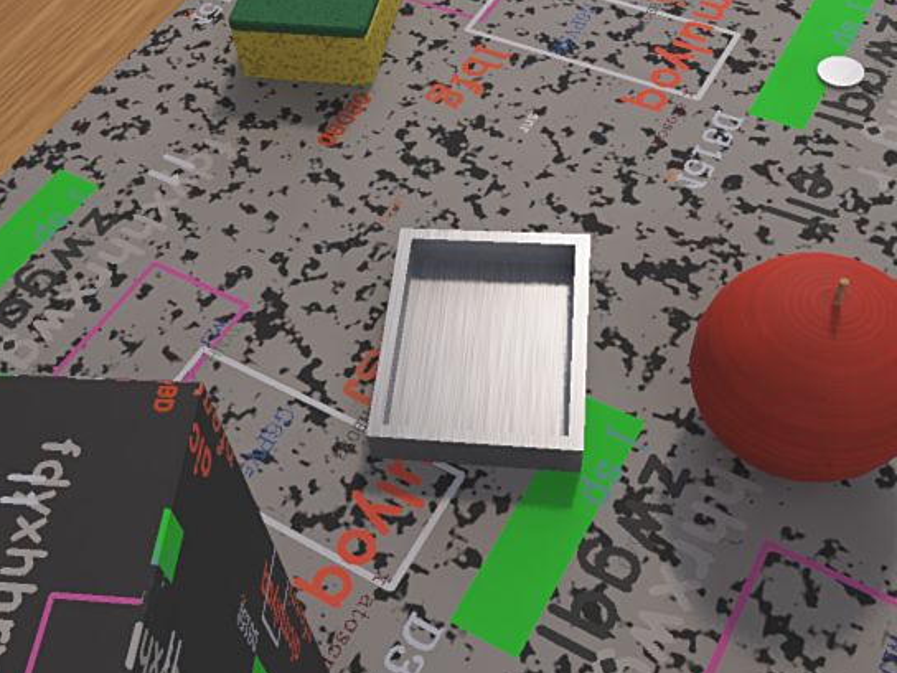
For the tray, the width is 76 mm.
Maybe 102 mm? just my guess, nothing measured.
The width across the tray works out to 76 mm.
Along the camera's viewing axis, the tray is 405 mm out.
